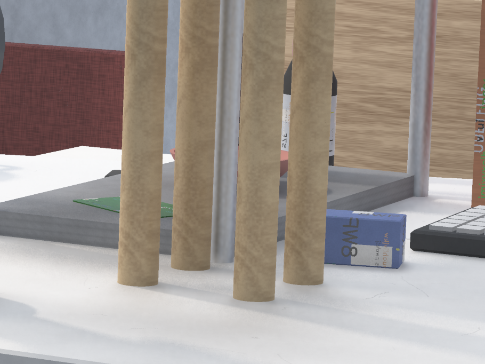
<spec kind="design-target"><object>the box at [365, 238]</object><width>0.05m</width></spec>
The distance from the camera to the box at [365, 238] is 1.58m.
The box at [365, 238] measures 0.03m across.
